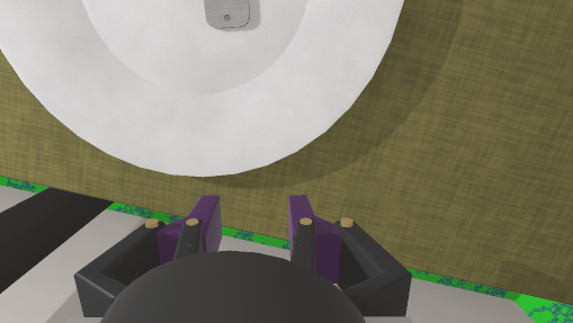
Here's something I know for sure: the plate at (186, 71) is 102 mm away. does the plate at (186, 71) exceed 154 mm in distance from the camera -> No
